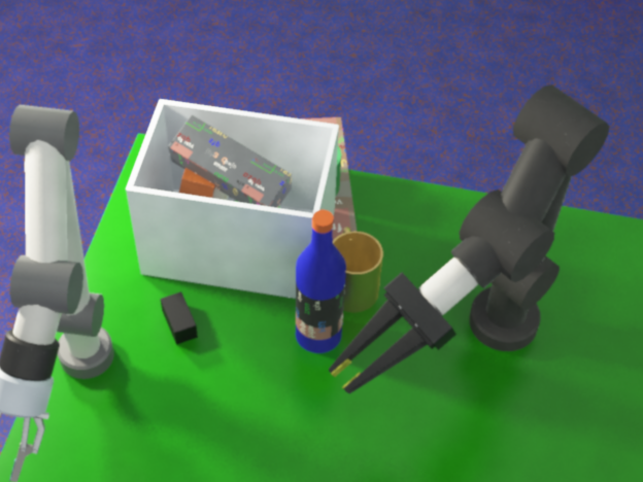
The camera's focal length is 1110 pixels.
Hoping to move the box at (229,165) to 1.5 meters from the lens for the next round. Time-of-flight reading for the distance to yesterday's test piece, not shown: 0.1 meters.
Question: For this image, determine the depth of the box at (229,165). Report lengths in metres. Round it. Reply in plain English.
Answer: I'd say 1.7 meters.

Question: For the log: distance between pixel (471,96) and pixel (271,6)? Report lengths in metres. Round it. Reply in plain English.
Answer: 0.8 meters or so.

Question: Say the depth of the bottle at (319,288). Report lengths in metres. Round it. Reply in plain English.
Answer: That's 1.7 meters.

